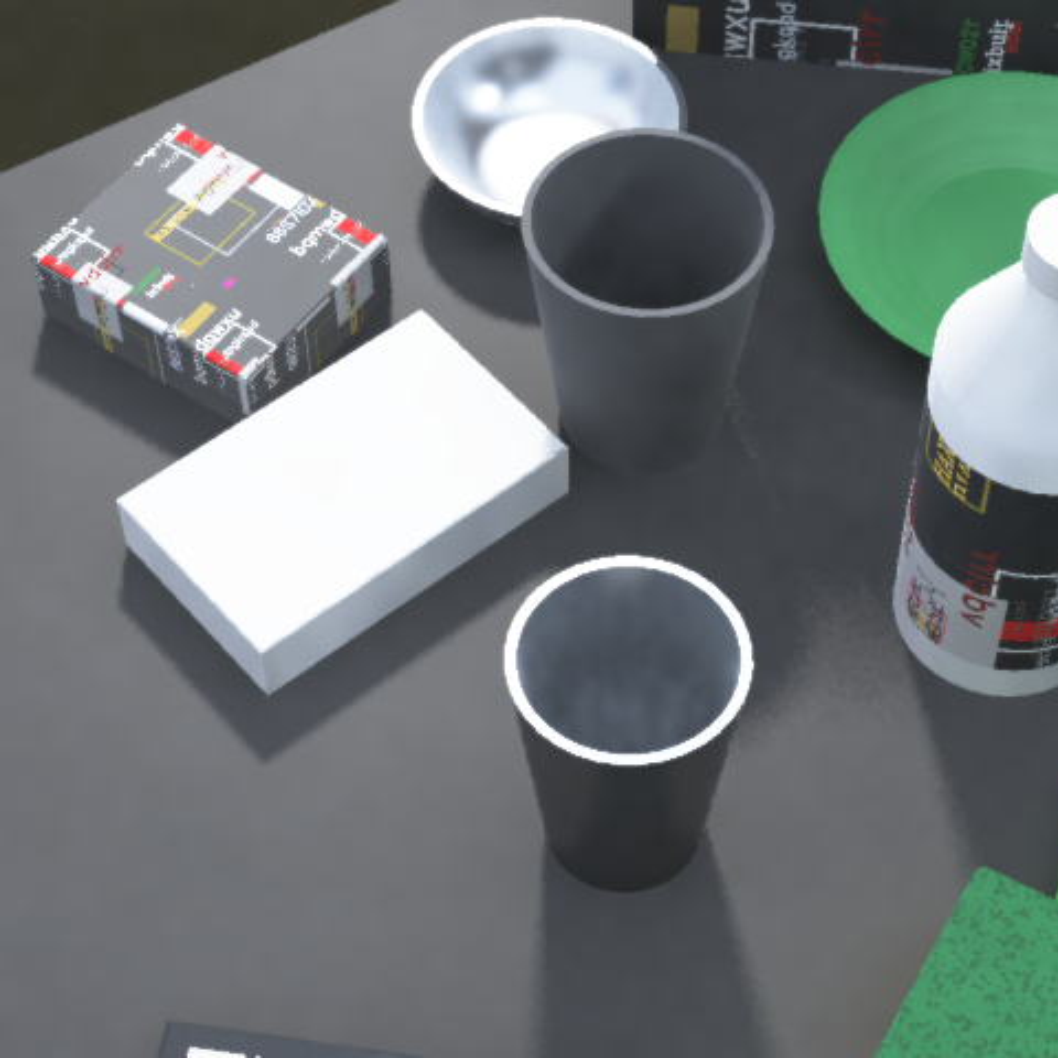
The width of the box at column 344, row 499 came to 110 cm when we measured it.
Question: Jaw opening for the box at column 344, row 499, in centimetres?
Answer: It looks closer to 8.1 cm, so I'd double-check that 110 cm.

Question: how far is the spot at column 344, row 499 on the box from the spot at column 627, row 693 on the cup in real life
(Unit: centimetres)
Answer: 11.9 cm

